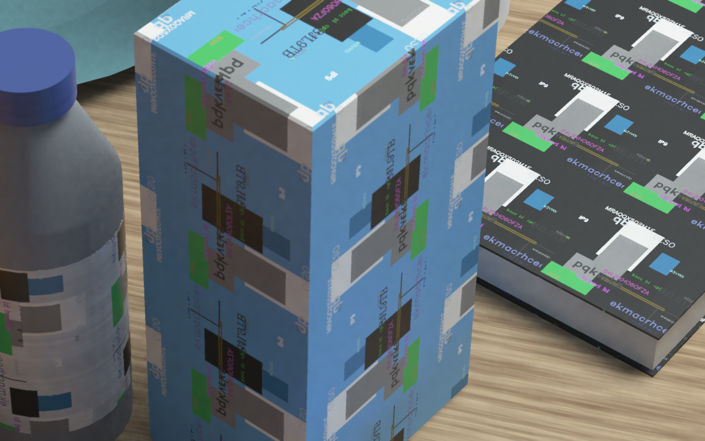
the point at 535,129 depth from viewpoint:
91cm.
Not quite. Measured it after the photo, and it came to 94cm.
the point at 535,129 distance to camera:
94cm.
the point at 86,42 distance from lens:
98cm.
